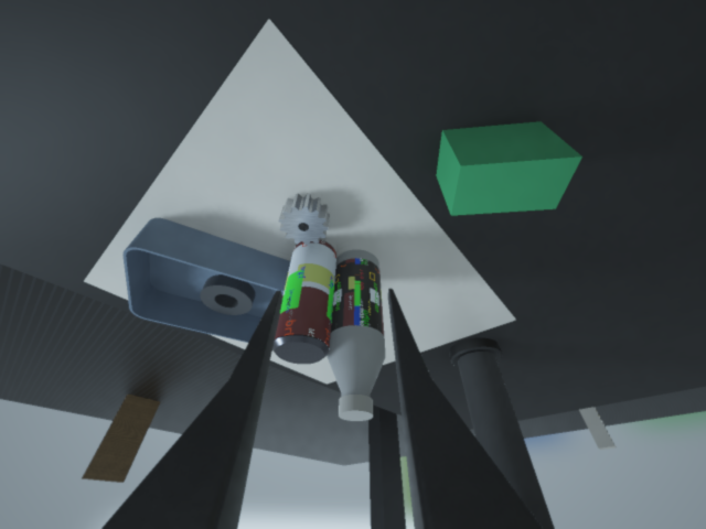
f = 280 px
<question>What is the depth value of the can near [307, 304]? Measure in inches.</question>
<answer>10.5 in</answer>
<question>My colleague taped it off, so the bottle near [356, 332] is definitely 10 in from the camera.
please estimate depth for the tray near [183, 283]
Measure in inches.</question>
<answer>14.7 in</answer>
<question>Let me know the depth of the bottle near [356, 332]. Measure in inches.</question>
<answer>10 in</answer>
